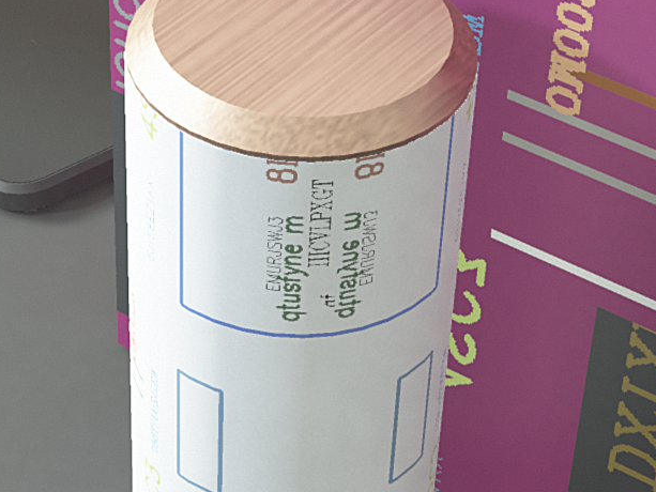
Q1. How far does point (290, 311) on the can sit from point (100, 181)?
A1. 183 mm

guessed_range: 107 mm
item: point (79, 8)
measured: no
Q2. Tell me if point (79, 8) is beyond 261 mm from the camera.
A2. yes

